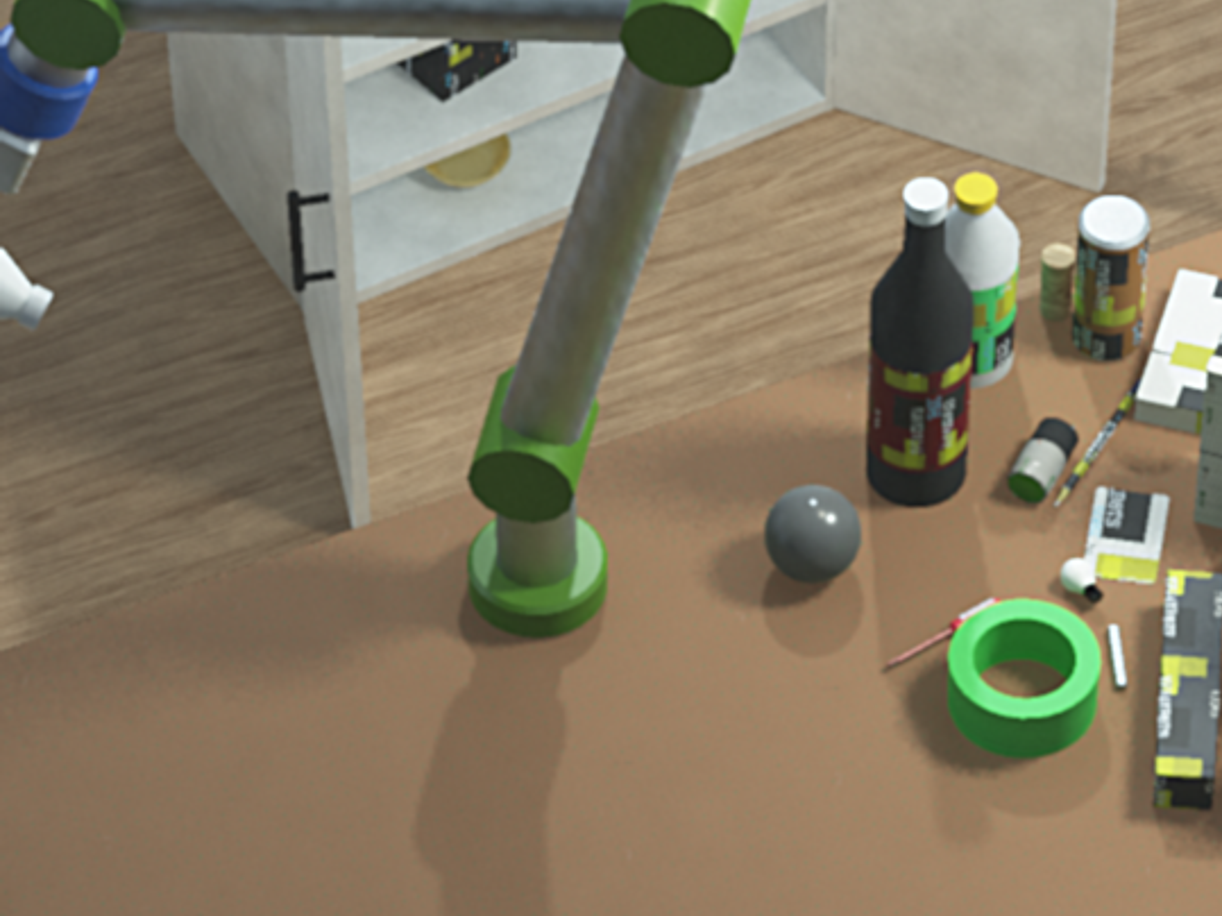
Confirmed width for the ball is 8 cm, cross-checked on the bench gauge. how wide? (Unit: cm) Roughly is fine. 8 cm
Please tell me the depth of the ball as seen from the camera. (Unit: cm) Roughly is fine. 556 cm
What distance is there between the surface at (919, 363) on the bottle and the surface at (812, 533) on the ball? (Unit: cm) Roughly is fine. 17 cm
